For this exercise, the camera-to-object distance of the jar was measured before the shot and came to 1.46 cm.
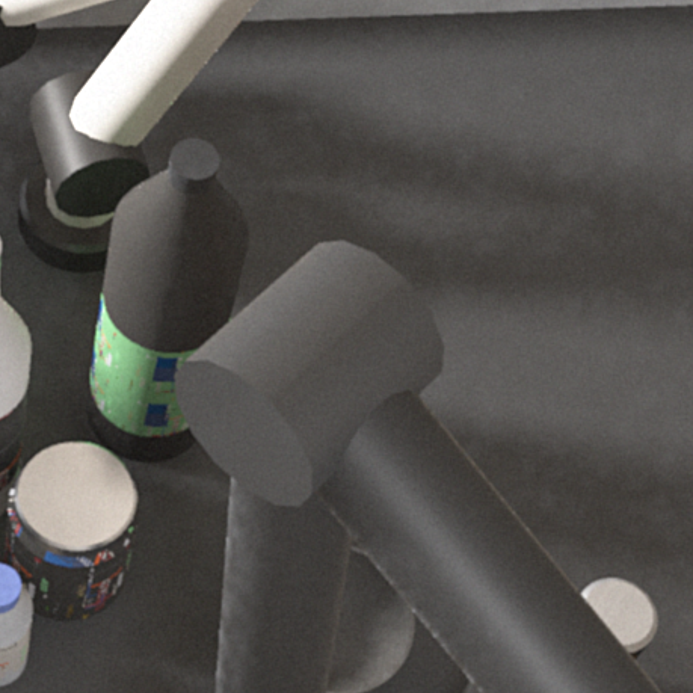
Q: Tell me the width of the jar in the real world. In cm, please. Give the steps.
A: 1.46 cm can't be right, so I'll go by the picture.
Distance from the camera ≈ 145.9 cm
Edge pixels: (6, 525), (134, 536)
Size in the image = √((134 - 6)² + (536 - 525)²) = 128 px
Focal length ≈ 2200 px
Physical size = distance from the camera · size in the image / focal length = 145.9 · 128 / 2200 = 8.5 cm
